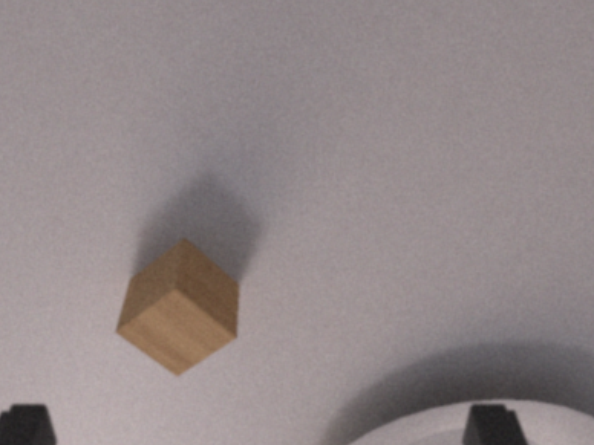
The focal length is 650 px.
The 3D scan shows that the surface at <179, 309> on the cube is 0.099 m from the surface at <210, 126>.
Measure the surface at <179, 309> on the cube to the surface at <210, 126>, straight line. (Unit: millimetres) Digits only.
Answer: 99
